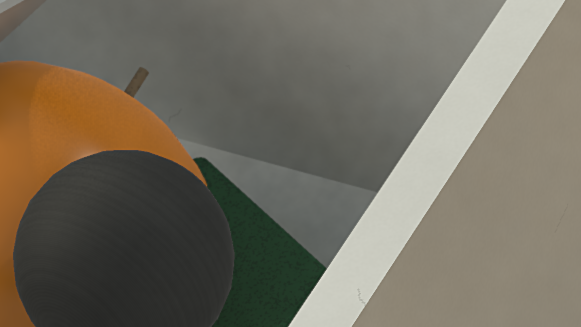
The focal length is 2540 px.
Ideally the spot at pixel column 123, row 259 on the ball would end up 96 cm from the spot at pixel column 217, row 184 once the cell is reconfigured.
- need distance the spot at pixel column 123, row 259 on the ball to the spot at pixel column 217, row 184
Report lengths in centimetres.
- approx. 13.4 cm
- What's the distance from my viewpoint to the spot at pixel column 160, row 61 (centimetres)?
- approx. 63.2 cm
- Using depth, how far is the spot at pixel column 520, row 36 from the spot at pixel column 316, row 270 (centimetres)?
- approx. 11.6 cm
